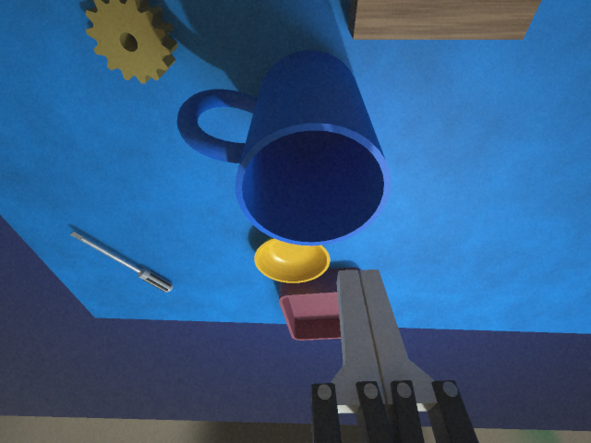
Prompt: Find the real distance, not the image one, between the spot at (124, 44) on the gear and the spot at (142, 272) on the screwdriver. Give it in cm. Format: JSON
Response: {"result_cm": 24.3}

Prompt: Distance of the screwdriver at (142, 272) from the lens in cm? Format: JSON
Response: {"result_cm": 33.4}

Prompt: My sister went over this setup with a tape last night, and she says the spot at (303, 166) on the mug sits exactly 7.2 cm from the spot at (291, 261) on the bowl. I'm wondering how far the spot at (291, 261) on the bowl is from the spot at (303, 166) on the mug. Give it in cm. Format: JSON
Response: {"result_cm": 7.2}

